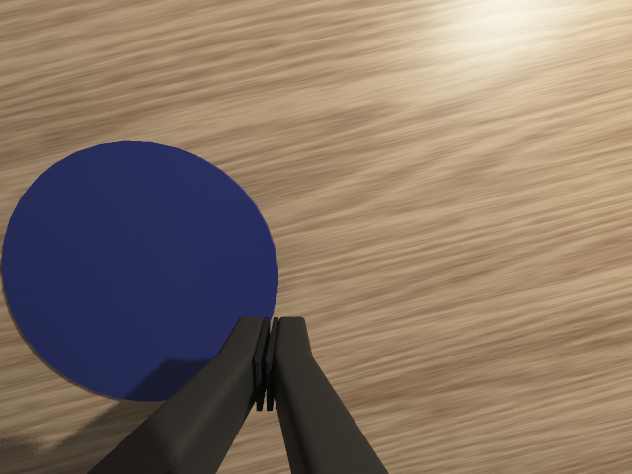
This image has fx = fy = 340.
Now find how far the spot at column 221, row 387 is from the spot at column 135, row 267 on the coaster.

Roughly 8.6 centimeters.

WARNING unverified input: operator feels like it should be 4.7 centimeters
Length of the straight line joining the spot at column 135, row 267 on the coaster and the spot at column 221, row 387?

Roughly 8.6 centimeters.

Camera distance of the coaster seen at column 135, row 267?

Roughly 13.2 centimeters.

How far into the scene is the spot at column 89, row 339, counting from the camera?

Roughly 13.6 centimeters.

